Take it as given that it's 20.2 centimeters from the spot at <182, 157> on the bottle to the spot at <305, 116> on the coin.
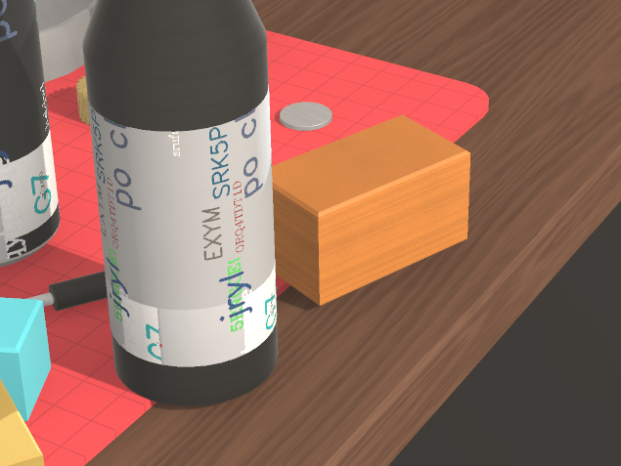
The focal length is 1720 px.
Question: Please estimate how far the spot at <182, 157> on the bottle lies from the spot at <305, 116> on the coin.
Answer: It's 20.2 centimeters.

